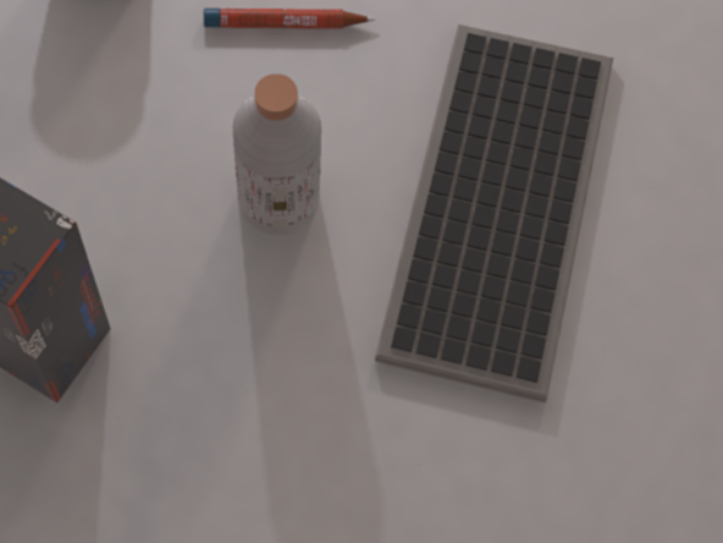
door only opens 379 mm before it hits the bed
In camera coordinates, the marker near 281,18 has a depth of 1210 mm.
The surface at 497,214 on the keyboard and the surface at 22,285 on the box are 399 mm apart.
